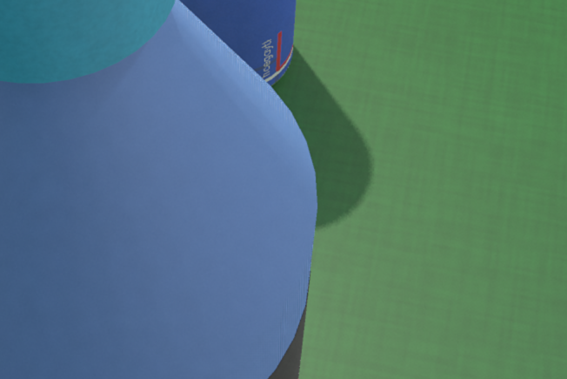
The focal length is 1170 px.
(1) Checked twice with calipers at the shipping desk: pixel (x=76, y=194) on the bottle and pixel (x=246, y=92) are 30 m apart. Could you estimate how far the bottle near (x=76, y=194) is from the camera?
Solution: 131 mm
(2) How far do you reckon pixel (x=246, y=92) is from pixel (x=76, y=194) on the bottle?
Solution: Roughly 30 mm. The 30 m figure must have the wrong number or unit.
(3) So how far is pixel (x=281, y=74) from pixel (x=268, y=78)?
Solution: 9 mm
